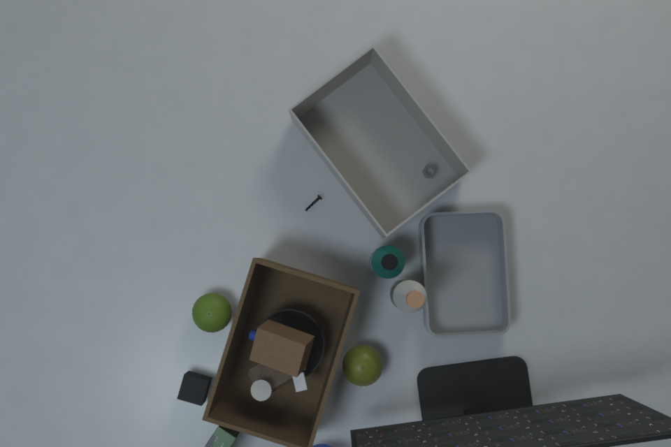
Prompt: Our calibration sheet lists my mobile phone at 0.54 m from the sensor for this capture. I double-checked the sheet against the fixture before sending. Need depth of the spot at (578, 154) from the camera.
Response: 1.59 m

